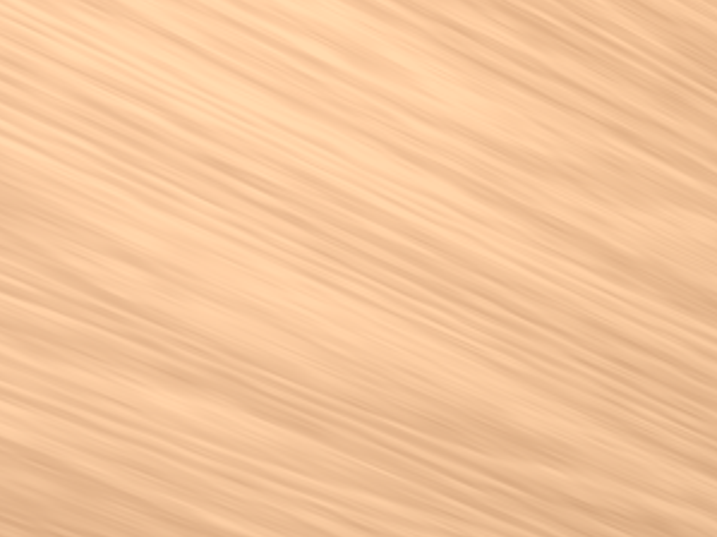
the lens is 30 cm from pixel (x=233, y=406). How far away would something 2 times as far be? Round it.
60 cm
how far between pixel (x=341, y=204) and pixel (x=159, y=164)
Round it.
6 cm
